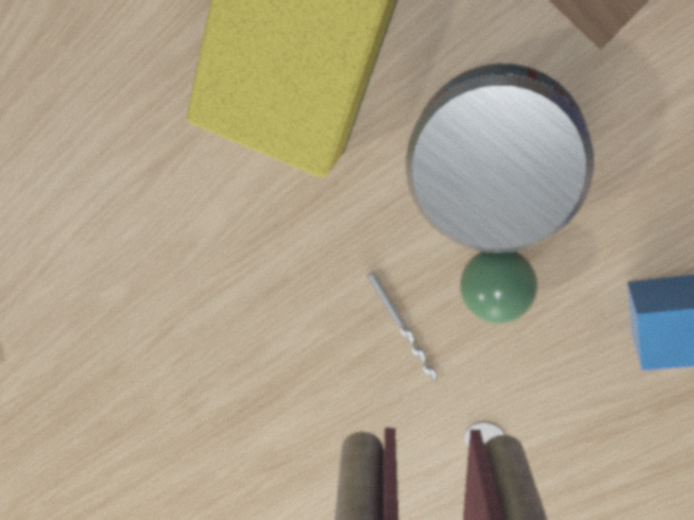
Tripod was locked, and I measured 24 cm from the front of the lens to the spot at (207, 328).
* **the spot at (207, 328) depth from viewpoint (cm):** 24
